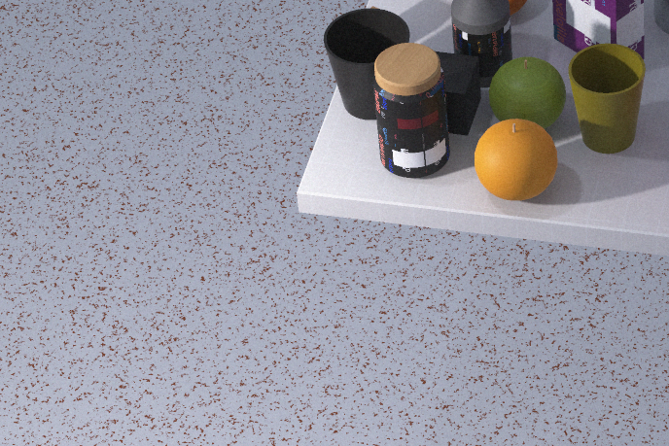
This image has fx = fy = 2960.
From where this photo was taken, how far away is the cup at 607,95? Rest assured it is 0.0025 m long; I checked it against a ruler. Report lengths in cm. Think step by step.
0.0025 m can't be right, so I'll go by the picture.
Actual size ≈ 10.8 cm
Edges: (606, 44), (606, 153)
Size in the image = 153 − 44 = 109 px
Distance = focal length × actual size / size in the image = 2960 × 10.8 / 109 = 293.3 cm
